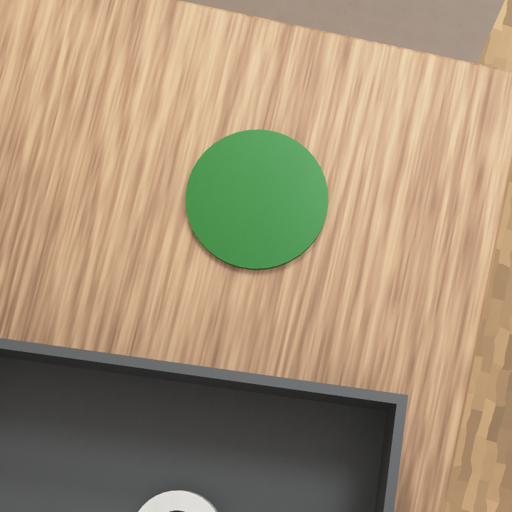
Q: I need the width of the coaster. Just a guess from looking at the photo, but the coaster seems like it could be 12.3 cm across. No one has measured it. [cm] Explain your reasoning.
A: Depth ~ 79.0 cm
Opposite edges: (185, 199), (328, 199)
Size in pixels = 328 - 185 = 143 px
Focal length ~ 1230 px
Physical size = depth * size in pixels / focal length = 79.0 * 143 / 1230 = 9.2 cm
